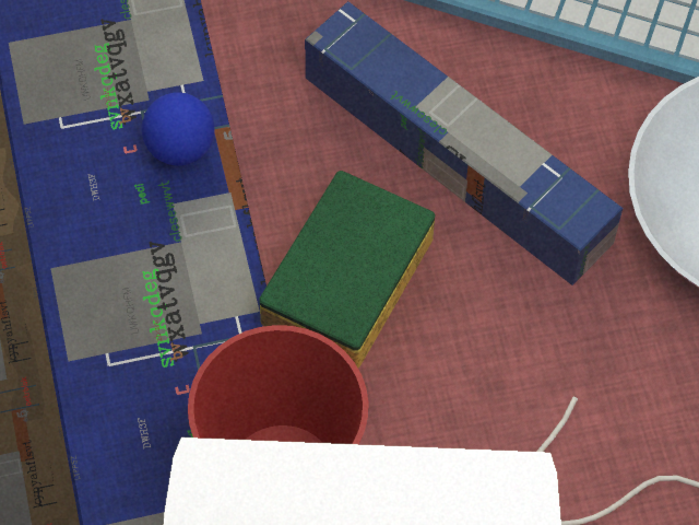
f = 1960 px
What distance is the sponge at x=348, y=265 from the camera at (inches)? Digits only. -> 43.2
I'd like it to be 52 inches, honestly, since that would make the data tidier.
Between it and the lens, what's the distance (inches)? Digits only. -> 43.2
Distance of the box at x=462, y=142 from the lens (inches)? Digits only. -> 44.2
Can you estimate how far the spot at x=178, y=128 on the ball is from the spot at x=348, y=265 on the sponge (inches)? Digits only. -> 5.1
